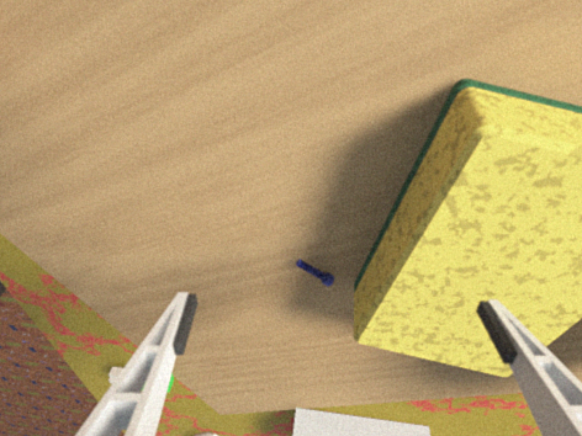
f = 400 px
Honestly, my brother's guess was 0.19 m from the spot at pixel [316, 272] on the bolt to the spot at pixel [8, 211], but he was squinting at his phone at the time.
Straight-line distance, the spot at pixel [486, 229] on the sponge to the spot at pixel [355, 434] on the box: 0.225 m.
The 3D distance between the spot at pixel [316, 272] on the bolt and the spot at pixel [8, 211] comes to 0.159 m.
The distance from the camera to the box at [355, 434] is 0.291 m.
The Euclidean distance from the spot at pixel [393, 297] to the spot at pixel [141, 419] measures 0.103 m.
